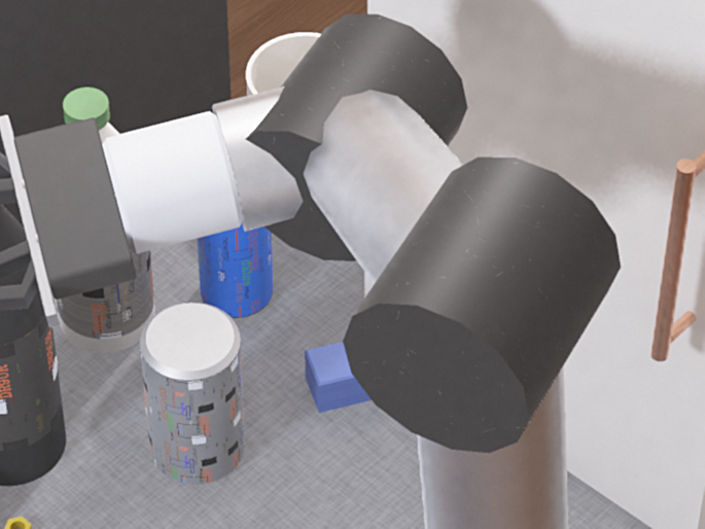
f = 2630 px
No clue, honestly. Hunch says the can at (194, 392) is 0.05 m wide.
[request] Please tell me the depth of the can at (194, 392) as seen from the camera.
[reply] 1.72 m.
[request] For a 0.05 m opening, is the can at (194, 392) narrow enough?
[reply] No.
